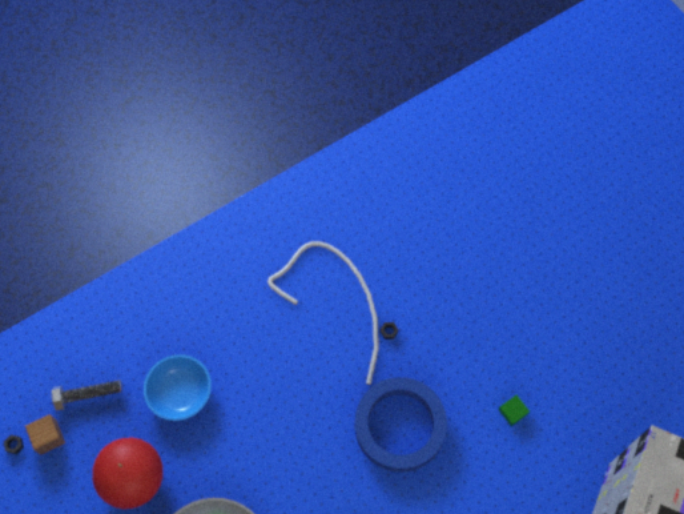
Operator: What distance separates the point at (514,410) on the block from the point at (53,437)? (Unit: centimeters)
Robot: 52.9
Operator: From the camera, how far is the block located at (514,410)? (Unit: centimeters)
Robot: 118.8
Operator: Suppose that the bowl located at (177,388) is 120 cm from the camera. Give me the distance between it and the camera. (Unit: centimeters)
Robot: 120
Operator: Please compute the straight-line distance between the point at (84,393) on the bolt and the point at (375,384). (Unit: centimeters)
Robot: 33.7
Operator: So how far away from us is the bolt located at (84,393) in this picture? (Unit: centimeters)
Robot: 118.5
